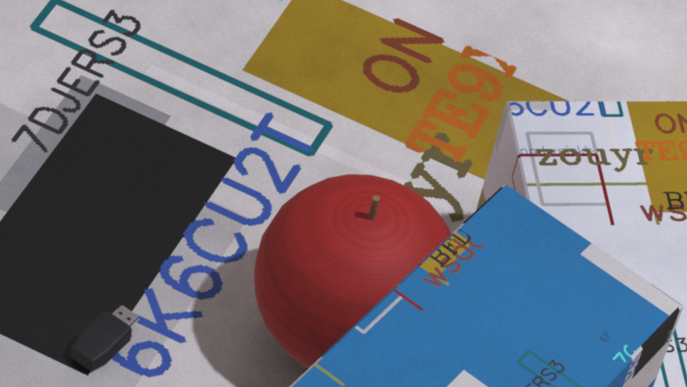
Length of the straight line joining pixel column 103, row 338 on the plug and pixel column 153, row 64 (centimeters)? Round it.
14 cm.
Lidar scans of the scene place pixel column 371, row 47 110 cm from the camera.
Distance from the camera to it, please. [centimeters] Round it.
110 cm.
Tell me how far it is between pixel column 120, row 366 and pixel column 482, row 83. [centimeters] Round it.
20 cm.
